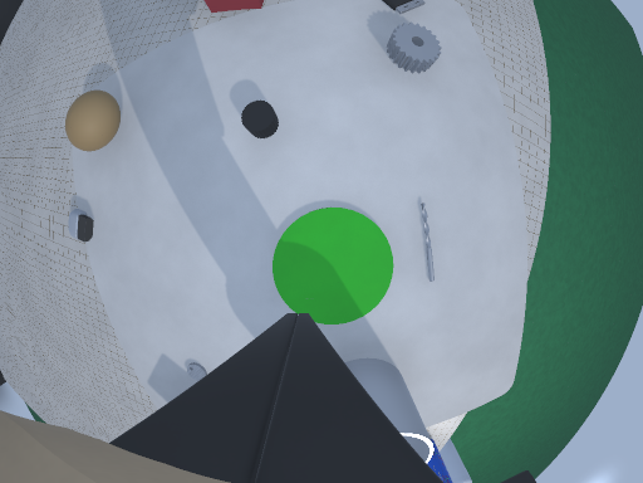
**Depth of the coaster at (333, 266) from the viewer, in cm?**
Looks like 18 cm.

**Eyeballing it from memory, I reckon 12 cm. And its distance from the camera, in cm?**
Roughly 18 cm from the viewpoint.

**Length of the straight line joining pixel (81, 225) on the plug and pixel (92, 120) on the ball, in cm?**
That's roughly 10 cm.

